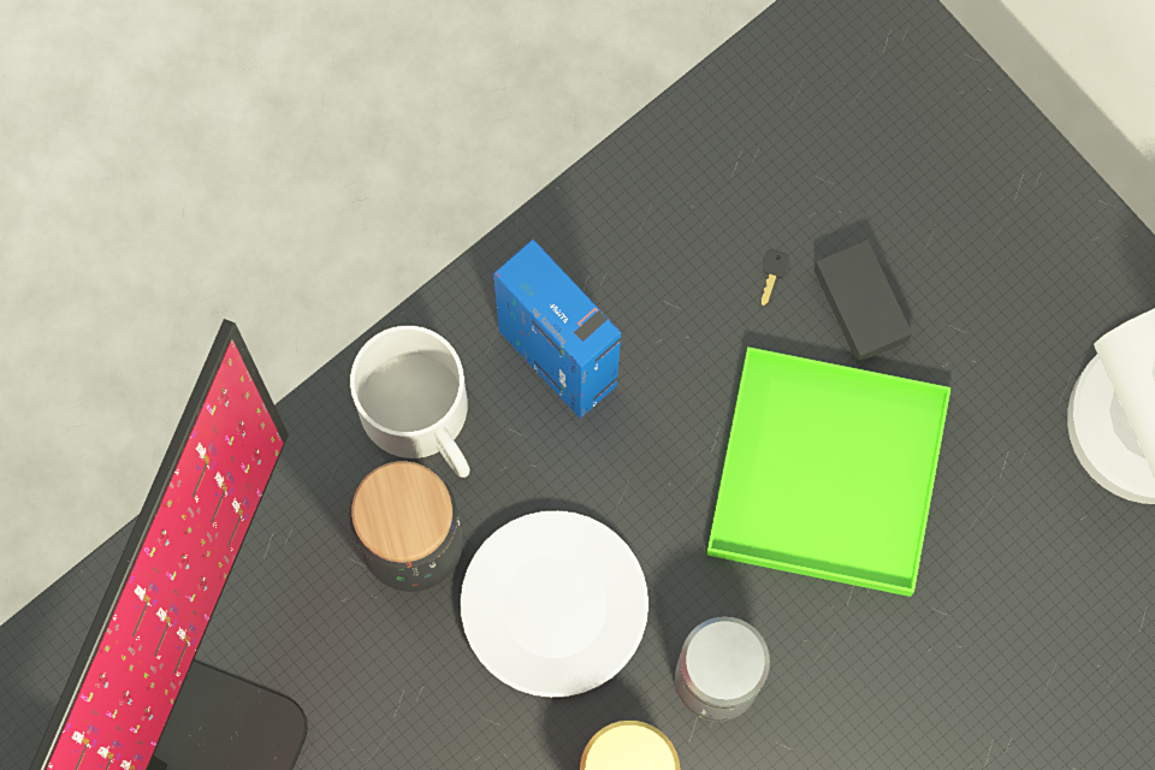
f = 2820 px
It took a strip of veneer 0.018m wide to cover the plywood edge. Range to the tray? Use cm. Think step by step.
Real span ≈ 16.6 cm
Opposite edges: (726, 451), (932, 492)
Span in the image = √((932 - 726)² + (492 - 451)²) = 210 px
Distance = focal length · real span / span in the image = 2820 · 16.6 / 210 = 222.9 cm
